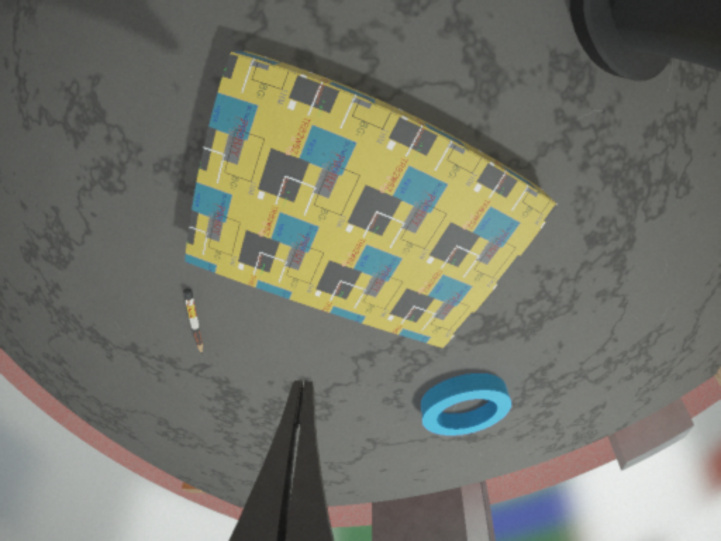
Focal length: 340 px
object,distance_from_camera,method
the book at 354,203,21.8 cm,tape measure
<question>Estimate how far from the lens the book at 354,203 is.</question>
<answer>21.8 cm</answer>
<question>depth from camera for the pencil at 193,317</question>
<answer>31.5 cm</answer>
